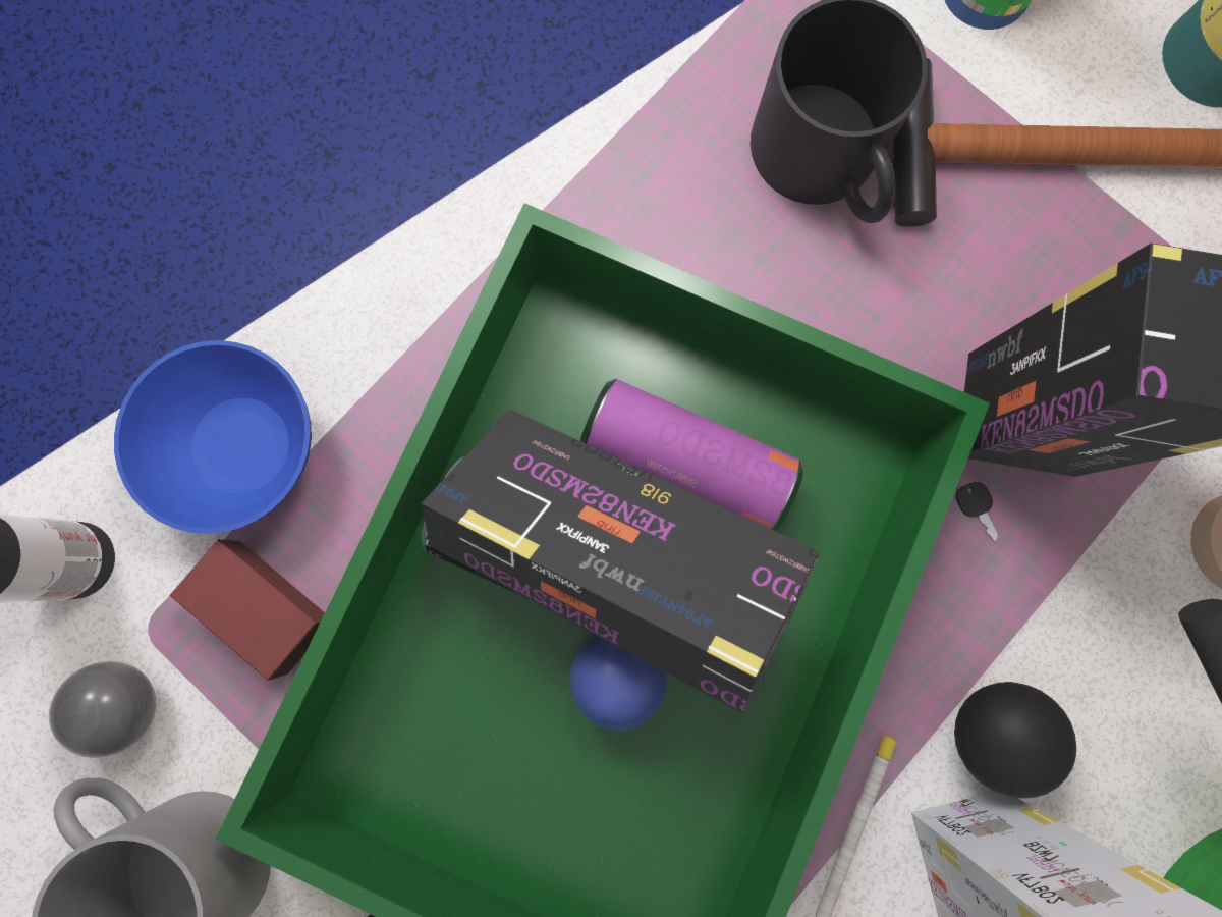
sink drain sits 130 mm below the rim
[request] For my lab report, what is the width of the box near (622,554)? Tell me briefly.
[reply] roughly 92 mm
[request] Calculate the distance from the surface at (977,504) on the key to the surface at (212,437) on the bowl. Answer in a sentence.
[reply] I get 508 mm.
